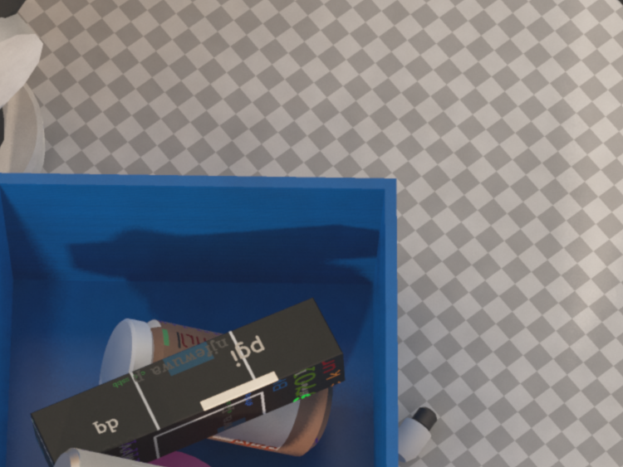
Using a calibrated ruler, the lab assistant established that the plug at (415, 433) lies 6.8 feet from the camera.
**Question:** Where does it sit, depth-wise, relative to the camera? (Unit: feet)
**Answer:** 6.8 feet.

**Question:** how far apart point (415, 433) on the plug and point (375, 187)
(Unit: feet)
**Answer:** Around 0.6 feet.

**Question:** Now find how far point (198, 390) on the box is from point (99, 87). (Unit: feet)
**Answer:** Around 1 foot.

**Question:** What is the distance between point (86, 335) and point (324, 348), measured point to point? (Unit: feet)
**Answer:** Around 0.7 feet.

